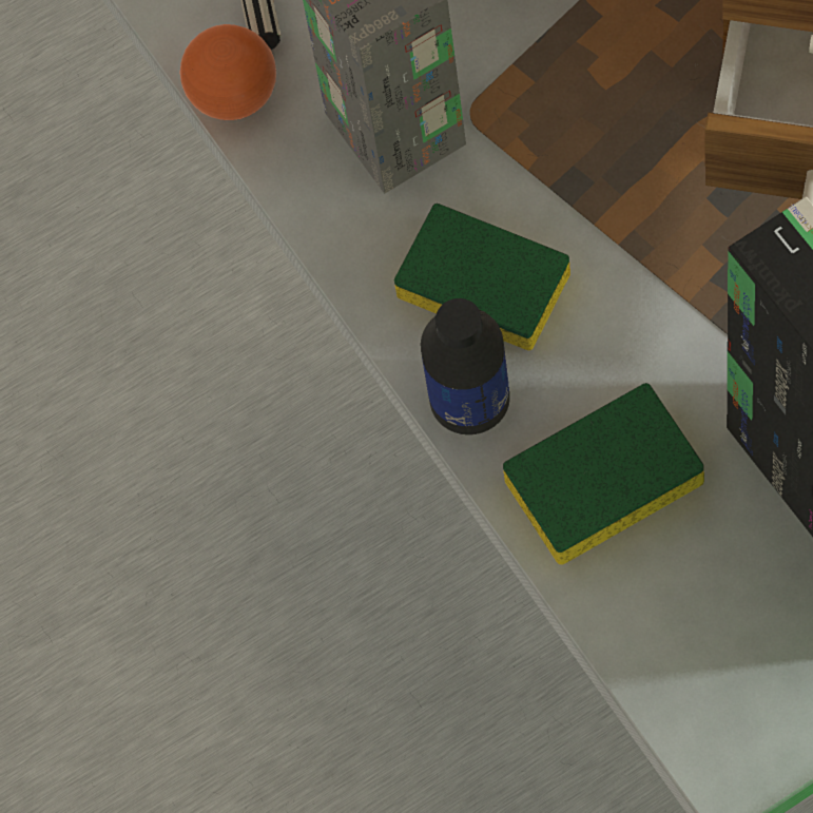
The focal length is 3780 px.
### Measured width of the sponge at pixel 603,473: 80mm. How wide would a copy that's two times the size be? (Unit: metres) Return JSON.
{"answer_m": 0.16}

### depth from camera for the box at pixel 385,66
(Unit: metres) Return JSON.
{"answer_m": 2.48}

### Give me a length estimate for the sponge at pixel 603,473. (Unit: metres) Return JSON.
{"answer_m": 0.12}

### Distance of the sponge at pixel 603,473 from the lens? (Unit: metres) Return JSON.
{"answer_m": 2.51}

